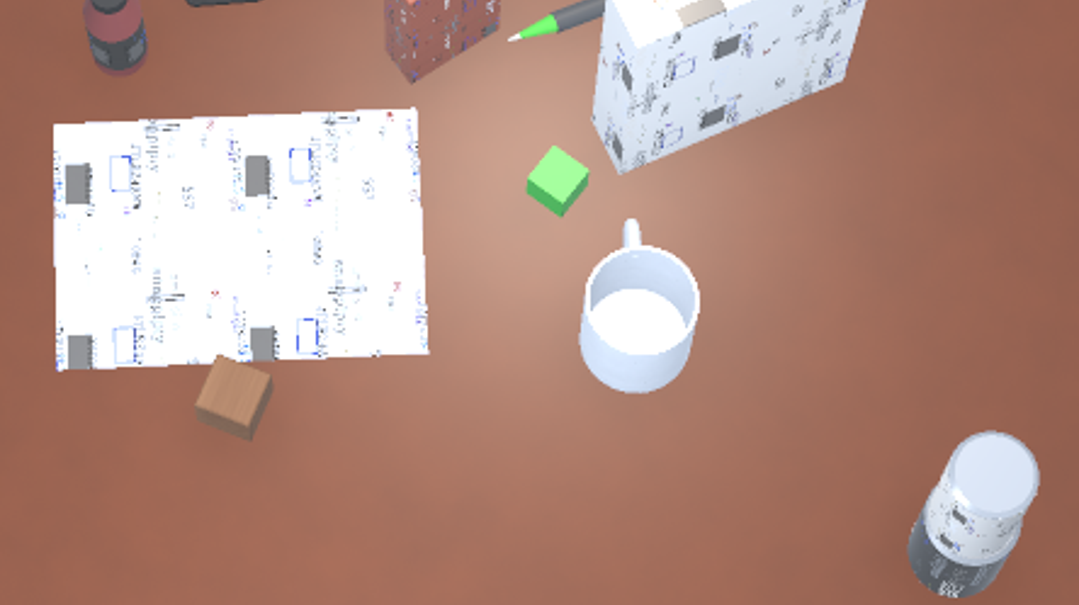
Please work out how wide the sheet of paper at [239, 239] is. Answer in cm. 21
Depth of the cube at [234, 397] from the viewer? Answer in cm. 291
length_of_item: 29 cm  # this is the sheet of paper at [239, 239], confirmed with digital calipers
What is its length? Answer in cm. 29
